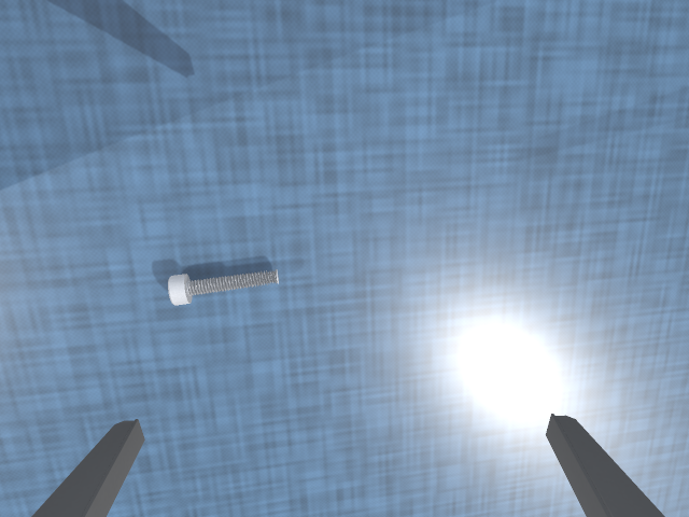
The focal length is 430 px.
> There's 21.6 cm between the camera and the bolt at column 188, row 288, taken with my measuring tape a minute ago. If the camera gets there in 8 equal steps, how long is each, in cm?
2.7 cm
